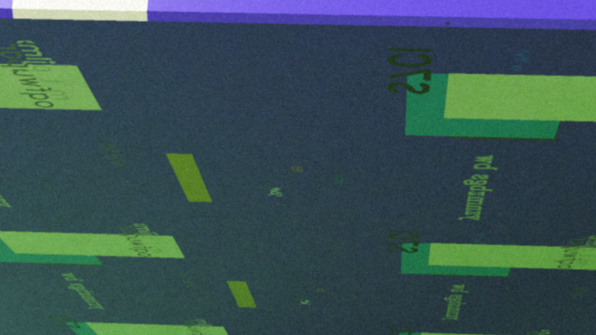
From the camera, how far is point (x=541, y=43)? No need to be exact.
Point (x=541, y=43) sits about 15 centimeters away.
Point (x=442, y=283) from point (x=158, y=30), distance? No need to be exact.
It comes to 12 centimeters.
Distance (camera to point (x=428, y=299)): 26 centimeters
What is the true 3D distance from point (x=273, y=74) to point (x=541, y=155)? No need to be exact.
Straight line: 4 centimeters.
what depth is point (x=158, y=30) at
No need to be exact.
That's 15 centimeters.
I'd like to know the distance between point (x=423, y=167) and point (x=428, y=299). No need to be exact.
Straight line: 8 centimeters.
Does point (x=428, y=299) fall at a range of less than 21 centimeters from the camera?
no
